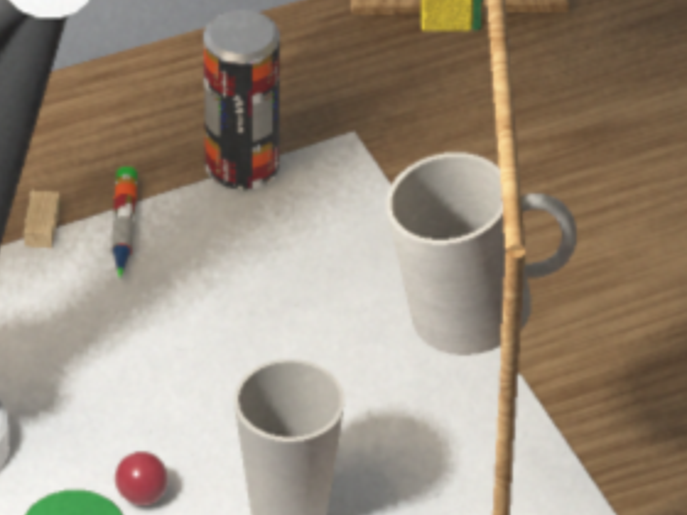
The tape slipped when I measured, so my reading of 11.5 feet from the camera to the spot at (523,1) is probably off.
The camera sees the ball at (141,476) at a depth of 9.9 feet.
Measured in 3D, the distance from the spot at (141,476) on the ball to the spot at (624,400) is 1.1 feet.
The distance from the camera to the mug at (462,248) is 9.2 feet.
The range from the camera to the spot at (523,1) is 11 feet.
